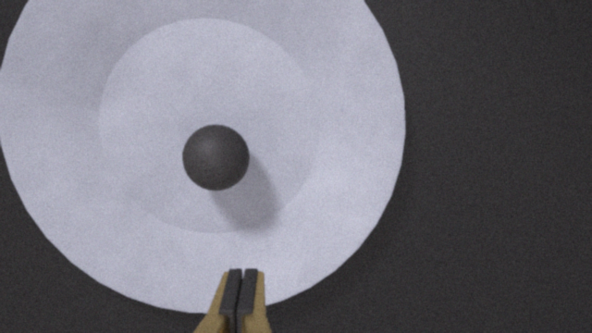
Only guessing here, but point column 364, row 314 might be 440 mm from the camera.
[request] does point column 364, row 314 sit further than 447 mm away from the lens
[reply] No
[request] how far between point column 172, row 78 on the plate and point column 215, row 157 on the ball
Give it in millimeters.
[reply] It's about 65 mm.
